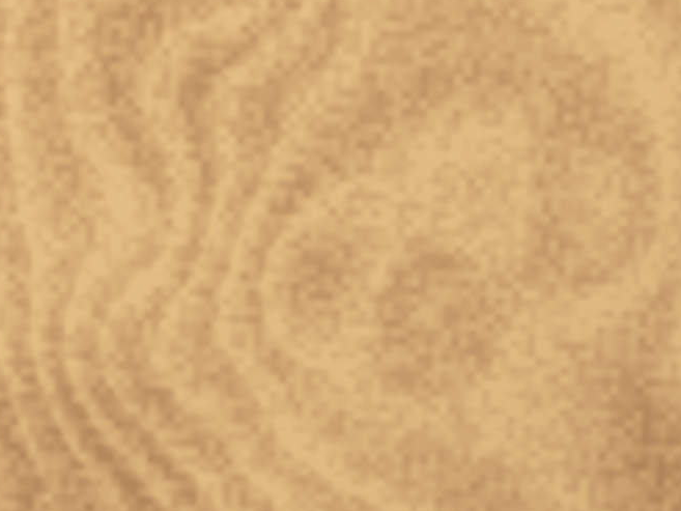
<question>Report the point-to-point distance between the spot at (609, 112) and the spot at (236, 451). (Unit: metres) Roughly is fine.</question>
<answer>approximately 0.05 meters</answer>
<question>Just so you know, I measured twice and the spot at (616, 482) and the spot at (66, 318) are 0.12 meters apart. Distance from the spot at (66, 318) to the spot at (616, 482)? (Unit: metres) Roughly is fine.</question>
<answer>0.12 meters</answer>
